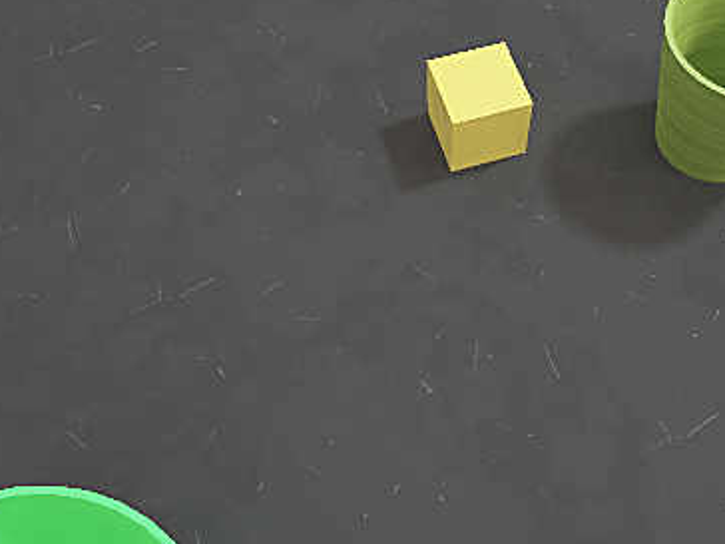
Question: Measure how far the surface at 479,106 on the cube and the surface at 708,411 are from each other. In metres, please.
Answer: 0.178

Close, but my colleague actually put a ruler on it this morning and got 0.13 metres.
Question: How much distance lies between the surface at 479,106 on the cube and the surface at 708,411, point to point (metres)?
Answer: 0.13

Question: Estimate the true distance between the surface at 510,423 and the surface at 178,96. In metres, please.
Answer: 0.184

